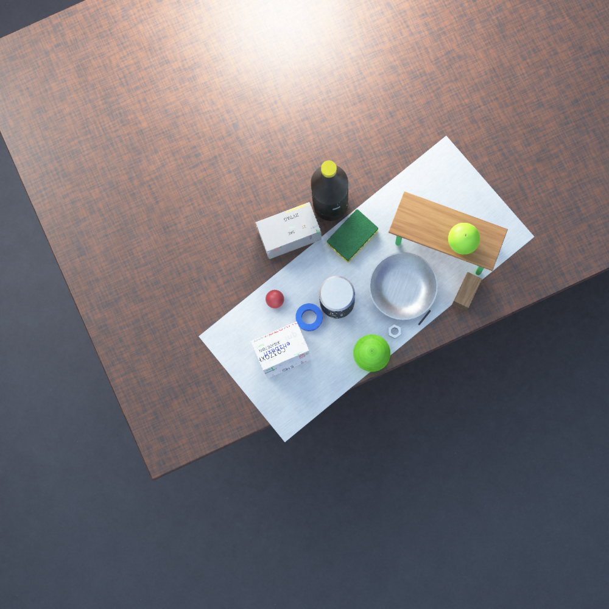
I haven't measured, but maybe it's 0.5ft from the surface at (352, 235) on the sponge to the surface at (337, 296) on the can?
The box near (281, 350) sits 8.7ft from the camera.
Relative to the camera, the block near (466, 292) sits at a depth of 9.1ft.
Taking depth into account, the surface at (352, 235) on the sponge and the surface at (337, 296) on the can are 0.6ft apart.
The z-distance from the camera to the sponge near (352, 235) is 9.3ft.
